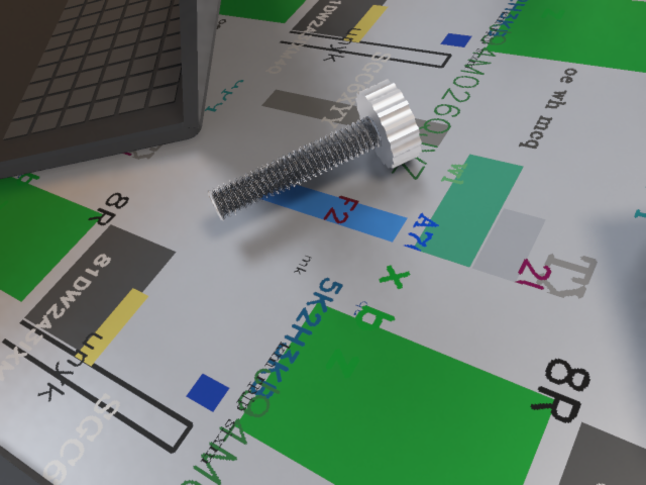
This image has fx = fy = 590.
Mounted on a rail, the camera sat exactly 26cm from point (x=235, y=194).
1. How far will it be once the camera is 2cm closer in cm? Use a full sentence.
It works out to 24cm.
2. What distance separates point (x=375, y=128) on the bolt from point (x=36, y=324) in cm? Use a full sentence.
The direct distance between point (x=375, y=128) on the bolt and point (x=36, y=324) works out to 18cm.
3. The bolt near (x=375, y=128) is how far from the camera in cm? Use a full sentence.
The bolt near (x=375, y=128) has a depth from the camera of 26.5cm.
